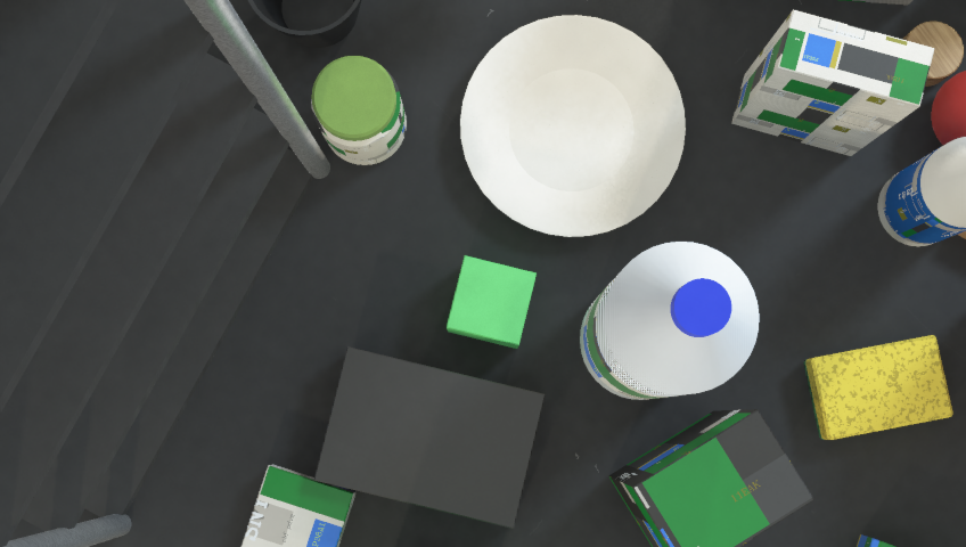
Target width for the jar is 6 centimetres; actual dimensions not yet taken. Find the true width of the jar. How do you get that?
Distance ≈ 97.2 cm
Edge pixels: (317, 124), (400, 96)
Size in the image = √((400 - 317)² + (124 - 96)²) = 88 px
Focal length ≈ 1430 px
Physical size = distance · size in the image / focal length = 97.2 · 88 / 1430 = 6.0 cm
